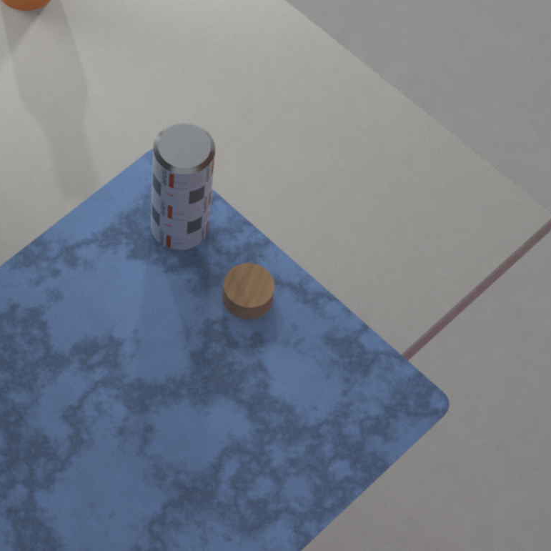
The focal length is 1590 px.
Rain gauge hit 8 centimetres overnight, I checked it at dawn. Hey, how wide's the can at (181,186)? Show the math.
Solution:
Distance from the camera ≈ 137.5 cm
Opposite edges: (152, 184), (211, 188)
Size in the image = √((211 - 152)² + (188 - 184)²) = 59 px
Actual size = distance from the camera × size in the image / focal length = 137.5 × 59 / 1590 = 5.1 cm
